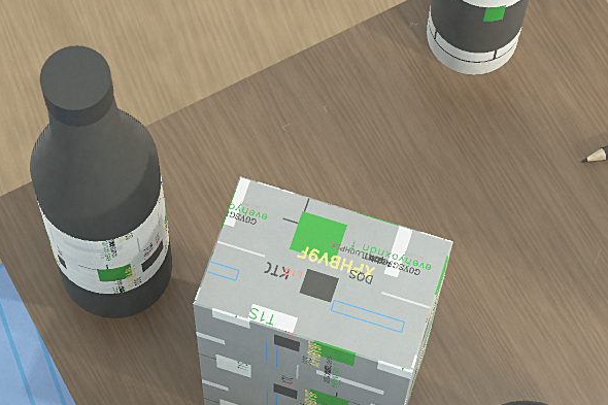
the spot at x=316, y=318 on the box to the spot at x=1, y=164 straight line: 125cm.
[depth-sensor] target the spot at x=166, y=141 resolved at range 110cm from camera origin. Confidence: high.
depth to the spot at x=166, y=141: 110cm.
